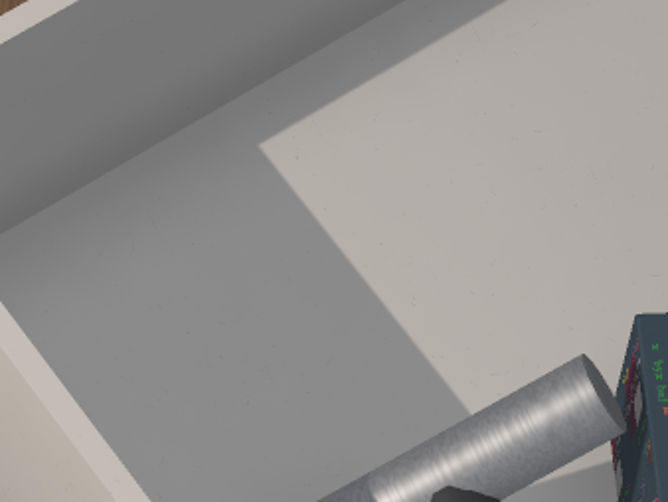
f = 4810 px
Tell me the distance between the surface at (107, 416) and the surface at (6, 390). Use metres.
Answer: 0.11 m
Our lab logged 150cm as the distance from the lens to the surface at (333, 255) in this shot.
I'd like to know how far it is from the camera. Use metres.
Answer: 1.5 m
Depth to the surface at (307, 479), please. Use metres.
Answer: 1.46 m
